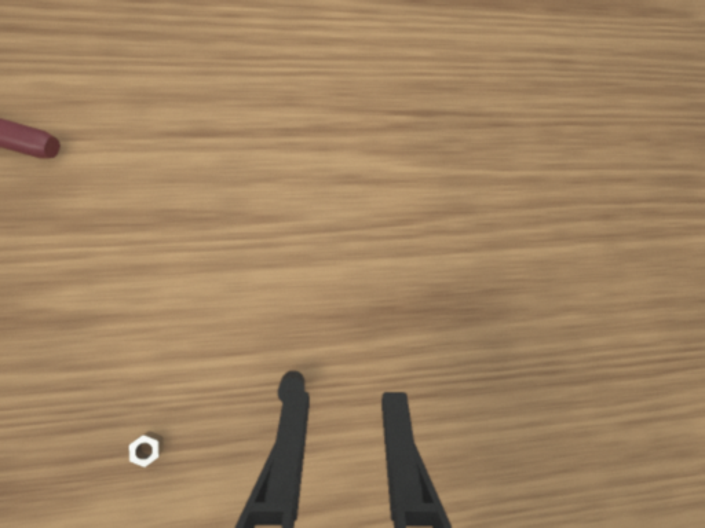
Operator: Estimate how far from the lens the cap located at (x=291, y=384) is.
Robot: About 21.5 cm.
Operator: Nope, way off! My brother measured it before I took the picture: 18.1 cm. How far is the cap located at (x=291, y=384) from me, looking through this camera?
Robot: 18.1 cm.
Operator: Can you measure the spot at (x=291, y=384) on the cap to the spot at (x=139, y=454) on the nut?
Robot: About 8.8 cm.
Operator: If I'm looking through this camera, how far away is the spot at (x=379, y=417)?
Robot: About 20.5 cm.
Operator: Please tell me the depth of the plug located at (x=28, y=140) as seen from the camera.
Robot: About 18.4 cm.
